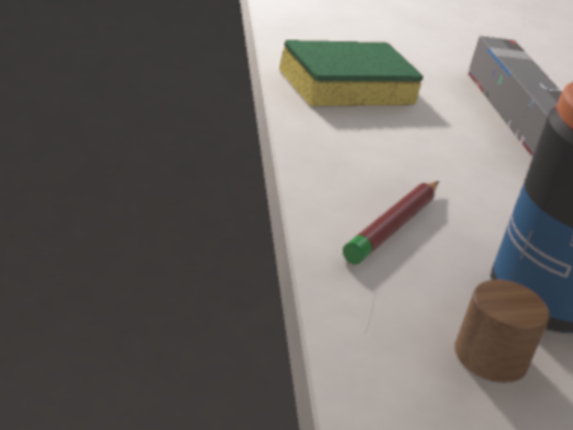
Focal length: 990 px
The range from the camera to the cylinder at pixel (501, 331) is 55.4 cm.
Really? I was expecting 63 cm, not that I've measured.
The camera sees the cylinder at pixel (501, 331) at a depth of 55.4 cm.
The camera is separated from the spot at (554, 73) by 101.4 cm.
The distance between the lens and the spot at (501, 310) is 56.3 cm.
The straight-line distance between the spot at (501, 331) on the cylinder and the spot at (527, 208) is 9.1 cm.
